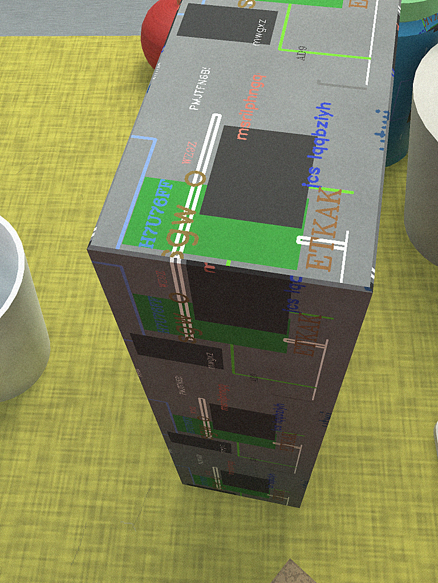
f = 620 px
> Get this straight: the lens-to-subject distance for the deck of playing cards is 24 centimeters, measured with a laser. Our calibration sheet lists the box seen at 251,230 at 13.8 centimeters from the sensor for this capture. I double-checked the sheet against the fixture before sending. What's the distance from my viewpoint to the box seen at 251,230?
13.8 centimeters.
